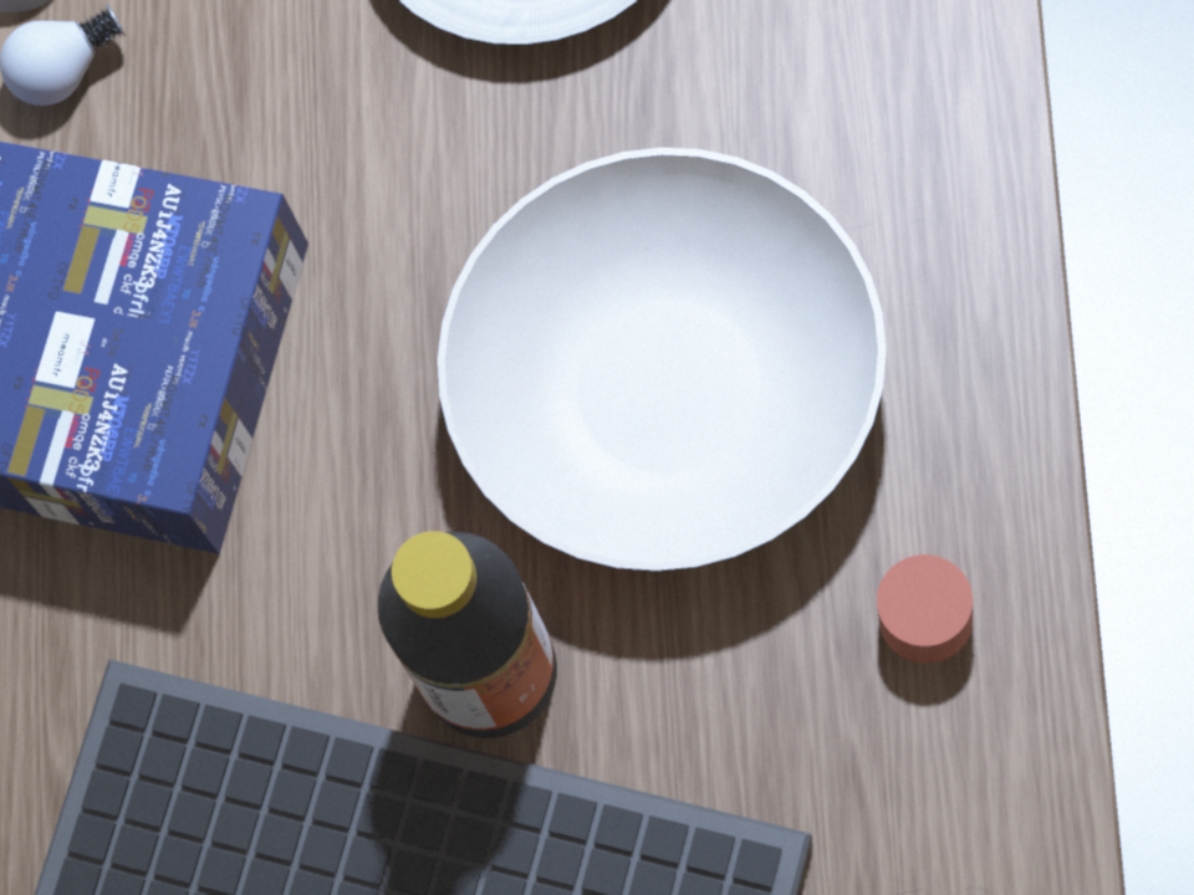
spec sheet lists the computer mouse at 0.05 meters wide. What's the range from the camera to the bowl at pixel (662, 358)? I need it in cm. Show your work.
Actual size ≈ 18.2 cm
Edges: (446, 417), (877, 300)
Size in pixels = sqrt((877 - 446)^2 + (417 - 300)^2) = 447 px
Focal length ≈ 3360 px
Depth = focal length * actual size / size in pixels = 3360 * 18.2 / 447 = 136.8 cm
